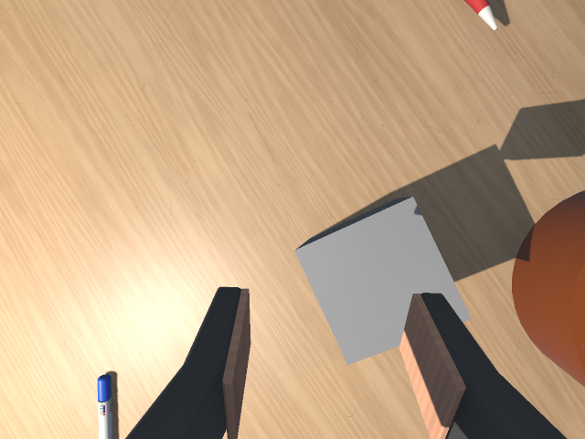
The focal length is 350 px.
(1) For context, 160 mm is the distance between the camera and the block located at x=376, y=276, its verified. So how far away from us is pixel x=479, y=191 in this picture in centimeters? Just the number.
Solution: 20.6
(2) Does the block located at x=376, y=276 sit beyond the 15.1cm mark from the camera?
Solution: yes
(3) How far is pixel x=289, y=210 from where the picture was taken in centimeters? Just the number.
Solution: 22.7
